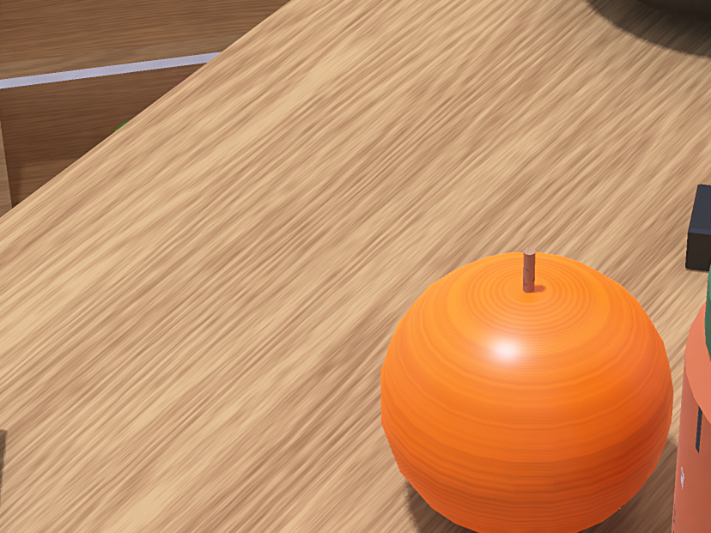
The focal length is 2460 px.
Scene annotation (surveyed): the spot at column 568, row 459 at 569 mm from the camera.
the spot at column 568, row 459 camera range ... 569 mm
